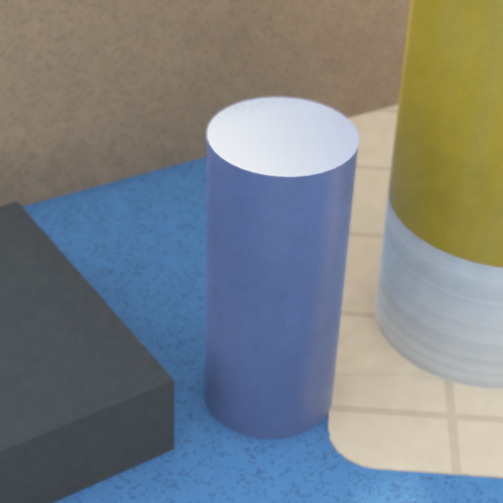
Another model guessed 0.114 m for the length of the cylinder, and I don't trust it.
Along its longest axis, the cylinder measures 0.085 m.
